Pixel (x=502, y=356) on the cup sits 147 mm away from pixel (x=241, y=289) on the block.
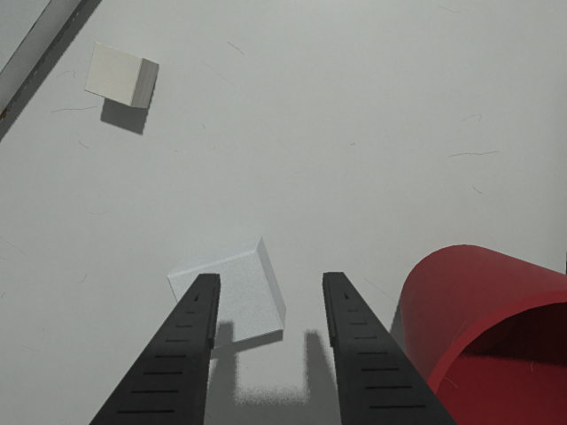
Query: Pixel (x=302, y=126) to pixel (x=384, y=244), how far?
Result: about 80 mm
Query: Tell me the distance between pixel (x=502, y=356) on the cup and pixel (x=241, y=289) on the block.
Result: 147 mm
